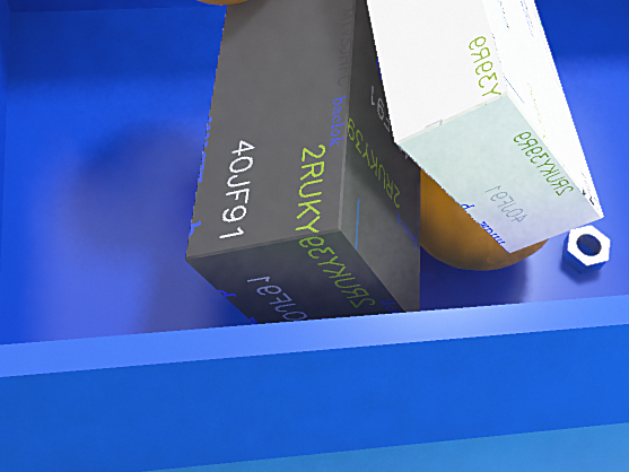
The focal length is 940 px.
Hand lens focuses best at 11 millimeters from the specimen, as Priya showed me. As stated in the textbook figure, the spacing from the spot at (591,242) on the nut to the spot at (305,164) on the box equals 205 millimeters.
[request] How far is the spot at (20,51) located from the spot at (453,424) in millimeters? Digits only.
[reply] 312
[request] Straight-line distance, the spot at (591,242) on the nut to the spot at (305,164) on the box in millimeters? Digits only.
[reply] 205
